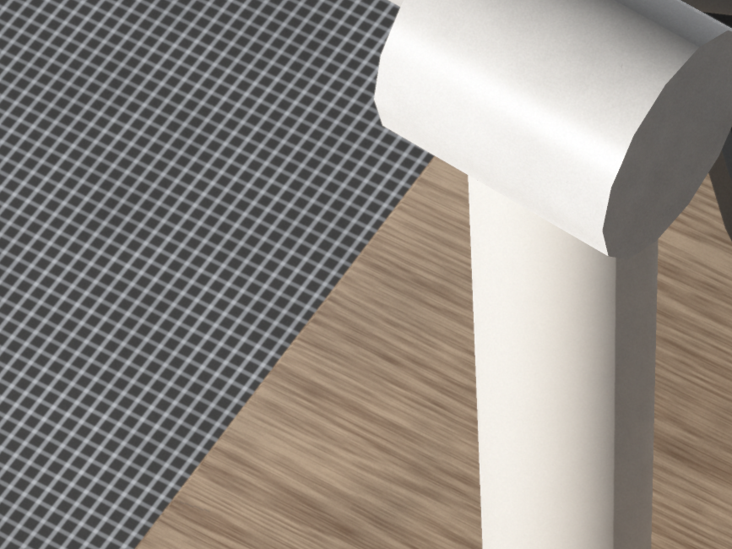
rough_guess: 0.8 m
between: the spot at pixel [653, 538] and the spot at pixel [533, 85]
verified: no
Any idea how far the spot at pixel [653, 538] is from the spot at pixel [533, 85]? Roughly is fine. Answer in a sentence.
The distance is about 0.6 m.
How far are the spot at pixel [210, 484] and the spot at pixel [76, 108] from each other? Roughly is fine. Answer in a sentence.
The distance is about 1.3 m.
